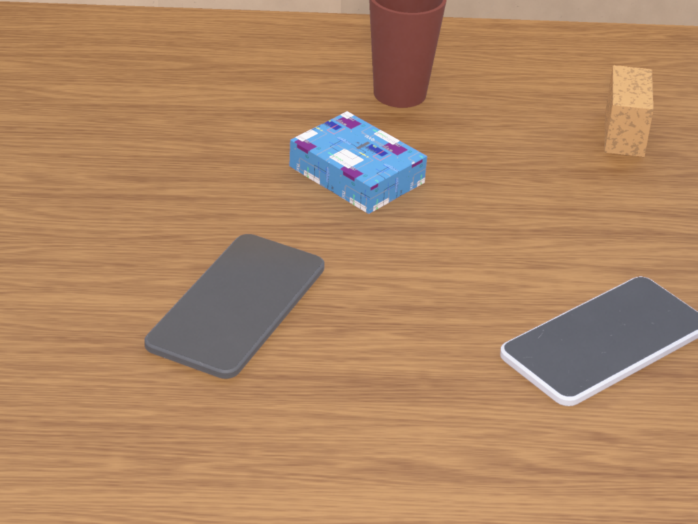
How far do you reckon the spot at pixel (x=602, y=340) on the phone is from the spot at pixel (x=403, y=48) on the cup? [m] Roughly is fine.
Around 0.3 metres
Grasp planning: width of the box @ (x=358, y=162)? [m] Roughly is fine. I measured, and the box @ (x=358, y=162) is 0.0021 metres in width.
0.0021 metres can't be right. It looks like about 0.1 metres.
